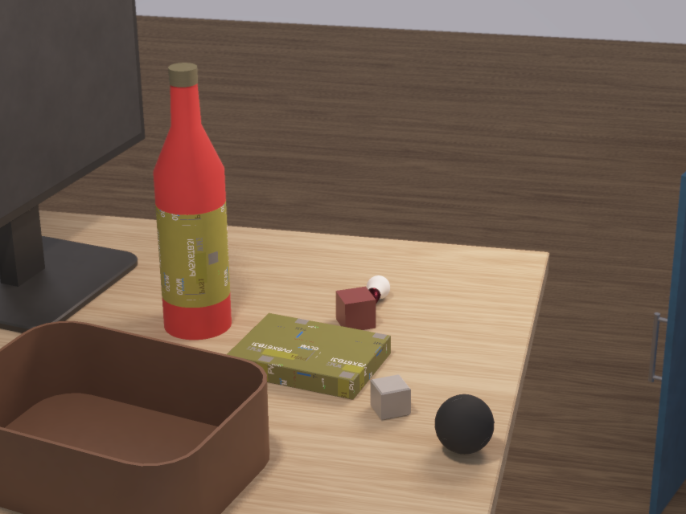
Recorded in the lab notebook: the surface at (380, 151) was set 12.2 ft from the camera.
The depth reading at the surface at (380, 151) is 12.2 ft.
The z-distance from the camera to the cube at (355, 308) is 4.1 ft.
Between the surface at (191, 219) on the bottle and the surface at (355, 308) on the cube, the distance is 0.5 ft.
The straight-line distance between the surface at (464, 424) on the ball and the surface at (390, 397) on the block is 0.3 ft.
